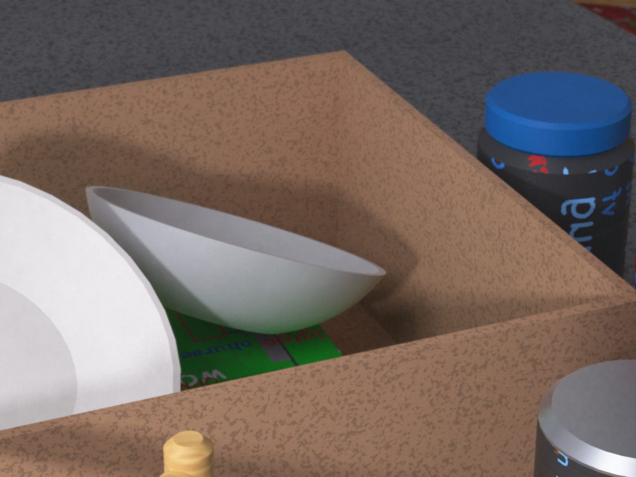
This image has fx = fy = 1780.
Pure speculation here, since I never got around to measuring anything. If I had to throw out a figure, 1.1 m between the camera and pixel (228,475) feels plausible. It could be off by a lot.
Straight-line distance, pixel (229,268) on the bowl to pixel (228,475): 0.13 m.
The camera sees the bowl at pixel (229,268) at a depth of 0.68 m.
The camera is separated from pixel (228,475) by 0.57 m.
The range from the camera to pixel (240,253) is 0.68 m.
